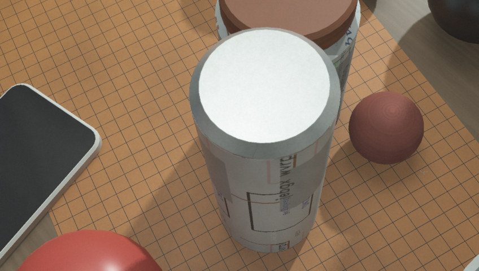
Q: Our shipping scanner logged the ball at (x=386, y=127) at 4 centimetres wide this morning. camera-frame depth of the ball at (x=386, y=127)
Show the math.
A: True span ≈ 4.0 cm (from the question)
Edges: (360, 153), (412, 101)
Span in pixels = √((412 - 360)² + (153 - 101)²) = 74 px
Focal length ≈ 580 px
Depth = focal length × true span / span in pixels = 580 × 4.0 / 74 = 31.4 cm
